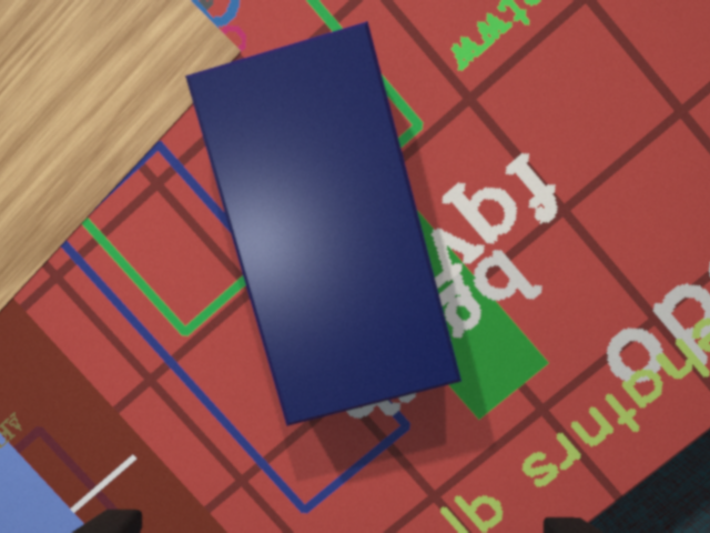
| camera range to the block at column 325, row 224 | 10.2 centimeters |
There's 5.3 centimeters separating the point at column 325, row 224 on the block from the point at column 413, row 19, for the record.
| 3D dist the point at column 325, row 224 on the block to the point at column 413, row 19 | 5.3 centimeters |
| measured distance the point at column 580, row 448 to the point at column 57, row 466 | 12.8 centimeters |
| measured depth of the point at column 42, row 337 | 12.1 centimeters |
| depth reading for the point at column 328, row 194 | 10.1 centimeters |
